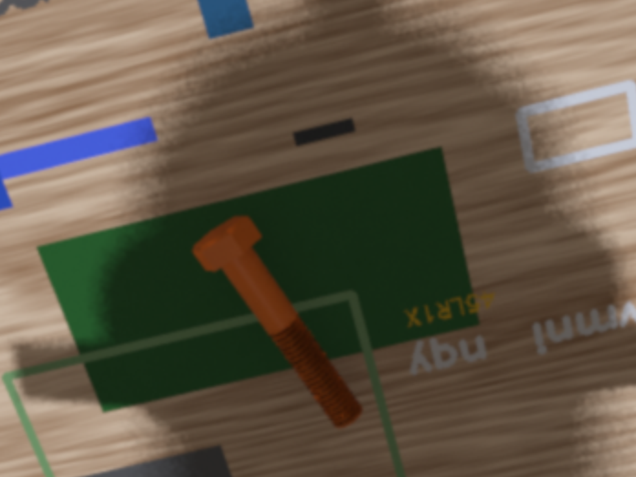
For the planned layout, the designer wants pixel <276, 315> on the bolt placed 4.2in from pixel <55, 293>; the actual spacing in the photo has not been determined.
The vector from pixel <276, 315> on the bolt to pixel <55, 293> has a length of 2in.
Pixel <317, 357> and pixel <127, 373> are 1.8in apart.
